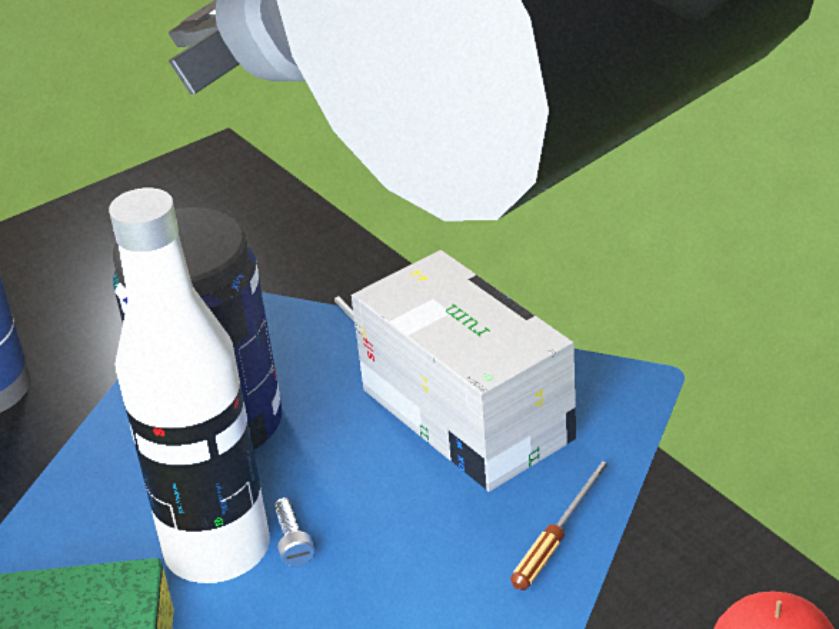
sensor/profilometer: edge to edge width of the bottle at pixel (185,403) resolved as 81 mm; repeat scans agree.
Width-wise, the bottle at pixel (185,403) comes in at 81 mm.
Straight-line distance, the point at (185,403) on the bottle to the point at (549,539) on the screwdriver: 300 mm.
